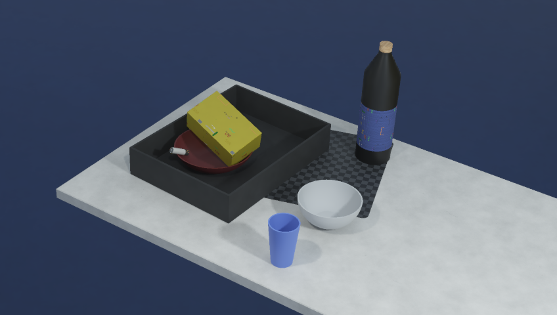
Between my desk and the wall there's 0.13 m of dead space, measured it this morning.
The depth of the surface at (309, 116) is 2.45 m.
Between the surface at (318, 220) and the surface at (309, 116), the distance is 0.39 m.
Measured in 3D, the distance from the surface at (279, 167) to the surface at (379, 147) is 0.27 m.
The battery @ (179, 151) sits 2.32 m from the camera.
